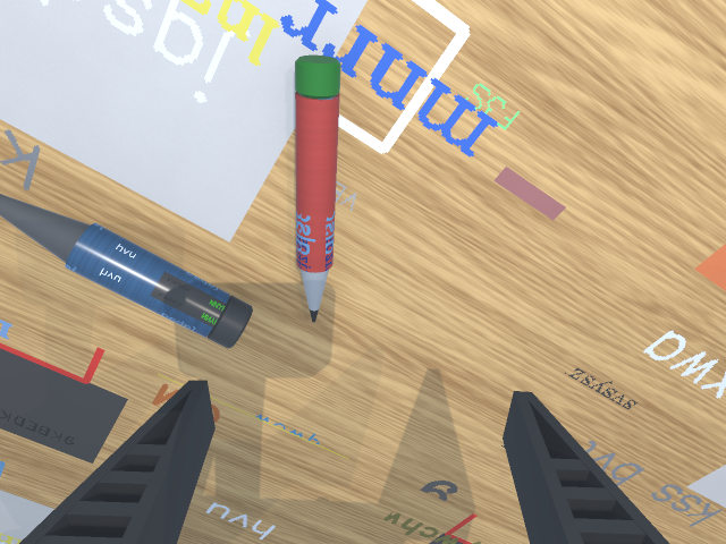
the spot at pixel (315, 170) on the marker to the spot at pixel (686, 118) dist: 11.1cm
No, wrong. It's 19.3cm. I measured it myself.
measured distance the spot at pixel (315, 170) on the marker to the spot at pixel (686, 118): 19.3cm
